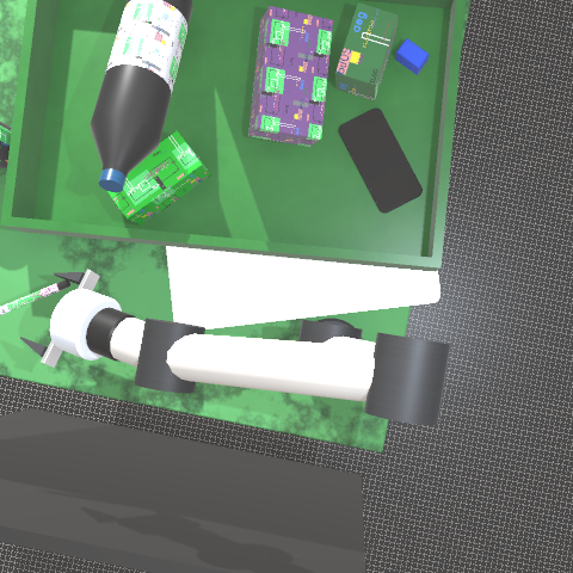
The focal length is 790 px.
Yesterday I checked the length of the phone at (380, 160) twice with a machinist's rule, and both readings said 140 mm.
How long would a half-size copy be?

70 mm.

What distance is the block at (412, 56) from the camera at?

1104 mm.

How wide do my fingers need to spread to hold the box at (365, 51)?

61 mm.

